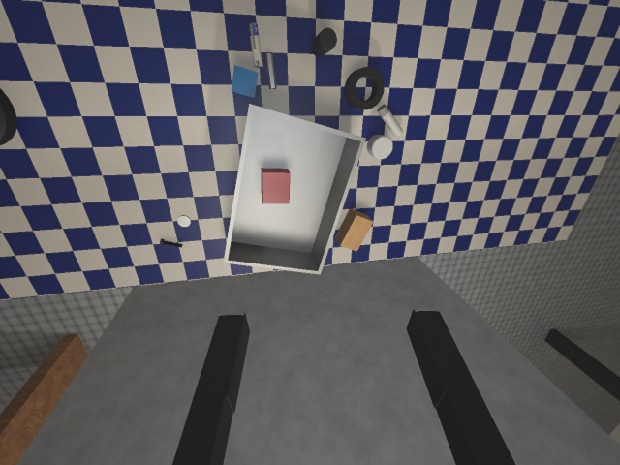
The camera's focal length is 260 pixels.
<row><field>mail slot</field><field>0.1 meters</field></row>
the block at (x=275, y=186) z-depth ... 0.38 meters.
